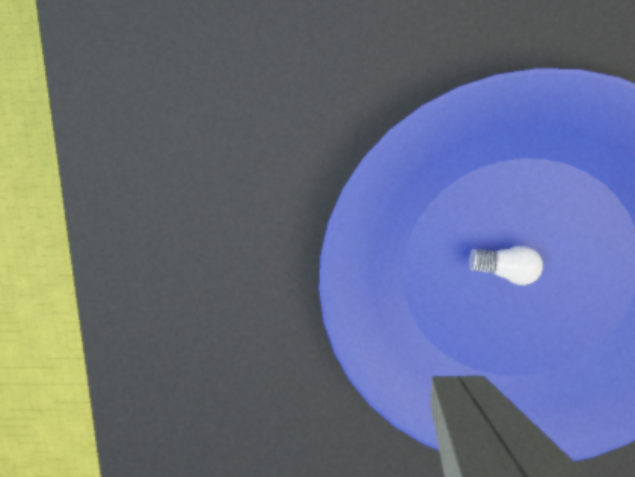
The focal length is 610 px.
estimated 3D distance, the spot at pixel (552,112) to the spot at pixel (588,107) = 1.9 cm.
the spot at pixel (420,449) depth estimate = 43.4 cm.
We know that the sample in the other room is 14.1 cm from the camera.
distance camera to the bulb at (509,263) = 37 cm.
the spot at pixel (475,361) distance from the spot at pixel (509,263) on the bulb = 7.7 cm.
